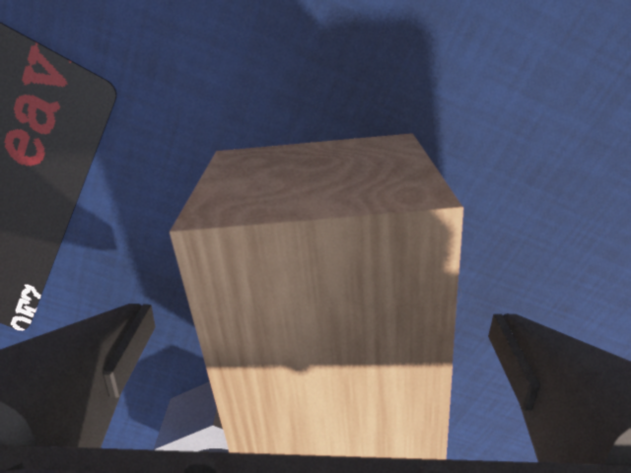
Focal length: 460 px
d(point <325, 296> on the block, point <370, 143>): 4 centimeters
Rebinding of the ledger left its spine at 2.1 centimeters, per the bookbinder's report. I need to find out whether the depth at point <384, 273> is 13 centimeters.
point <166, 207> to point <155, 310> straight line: 4 centimeters
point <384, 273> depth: 8 centimeters
